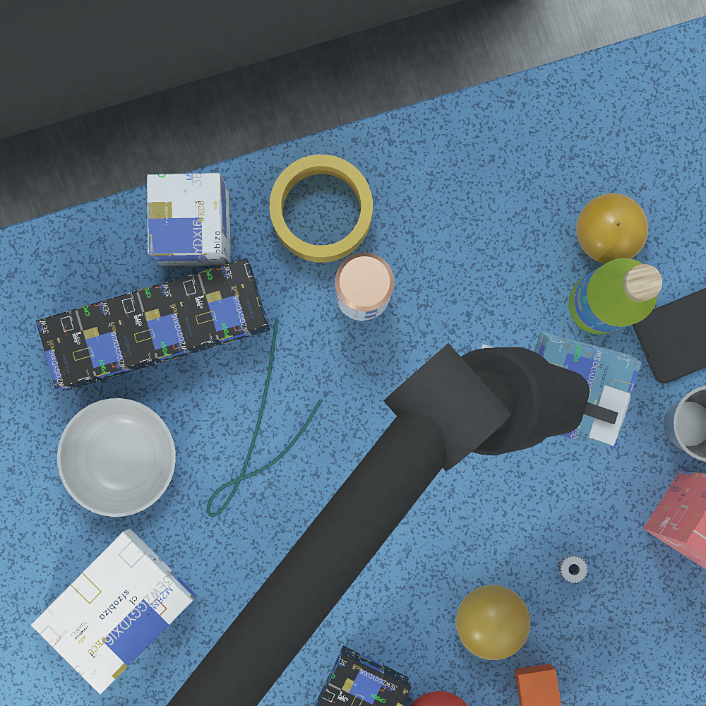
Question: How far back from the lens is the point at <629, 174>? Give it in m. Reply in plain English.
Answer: The camera is separated from the point at <629, 174> by 1.55 metres.

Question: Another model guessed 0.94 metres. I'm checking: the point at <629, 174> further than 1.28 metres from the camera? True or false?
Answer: true

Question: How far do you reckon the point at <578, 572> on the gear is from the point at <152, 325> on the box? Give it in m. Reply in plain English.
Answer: In the real scene, the point at <578, 572> on the gear and the point at <152, 325> on the box are separated by 0.47 metres, point to point.

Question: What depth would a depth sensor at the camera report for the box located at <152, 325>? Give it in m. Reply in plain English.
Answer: The distance between the lens and the box located at <152, 325> is 1.47 metres.

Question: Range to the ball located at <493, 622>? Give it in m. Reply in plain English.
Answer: The scene depth at the ball located at <493, 622> is 1.46 metres.

